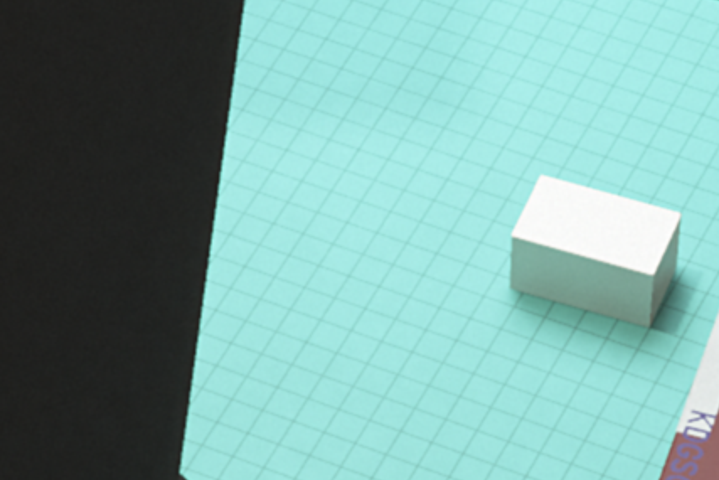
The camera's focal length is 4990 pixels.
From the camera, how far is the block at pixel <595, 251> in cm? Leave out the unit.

151.5

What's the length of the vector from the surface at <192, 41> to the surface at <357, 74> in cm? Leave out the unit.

50.9

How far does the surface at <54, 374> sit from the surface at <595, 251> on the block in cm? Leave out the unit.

38.4

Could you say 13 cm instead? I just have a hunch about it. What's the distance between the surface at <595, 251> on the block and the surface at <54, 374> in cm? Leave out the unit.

38.4

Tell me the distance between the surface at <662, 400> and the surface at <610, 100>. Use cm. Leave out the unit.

12.9

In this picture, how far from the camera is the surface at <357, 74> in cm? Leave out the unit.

160.1

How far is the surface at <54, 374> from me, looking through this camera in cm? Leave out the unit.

115.9

